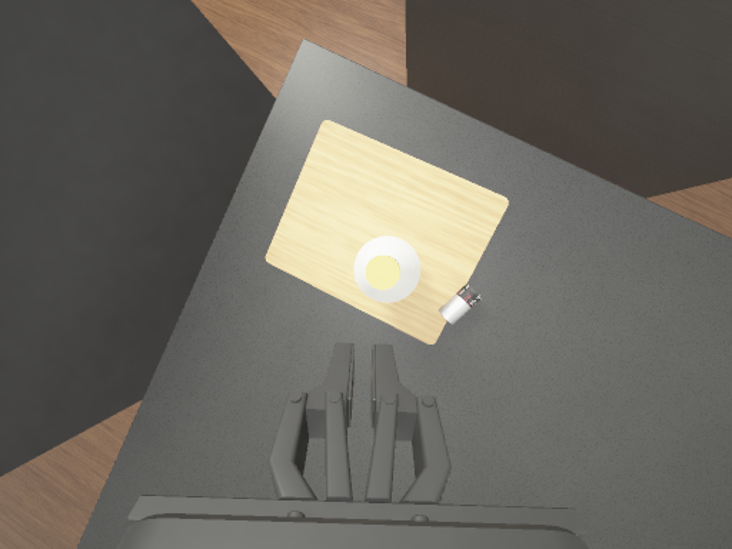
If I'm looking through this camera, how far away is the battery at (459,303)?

359 millimeters

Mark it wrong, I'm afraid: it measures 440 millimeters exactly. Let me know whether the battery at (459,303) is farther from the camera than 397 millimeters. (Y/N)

Y

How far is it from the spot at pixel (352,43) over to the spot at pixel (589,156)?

1146 millimeters

